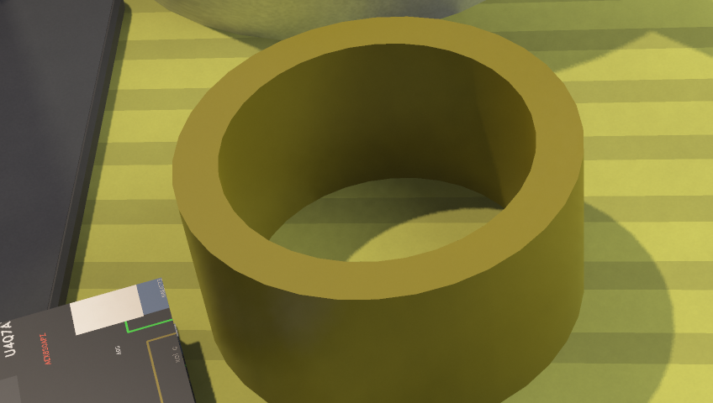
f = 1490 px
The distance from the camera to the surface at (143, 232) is 41.1 centimetres.
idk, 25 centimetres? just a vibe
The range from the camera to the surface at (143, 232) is 41.1 centimetres.
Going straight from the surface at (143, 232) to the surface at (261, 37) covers 8.7 centimetres.
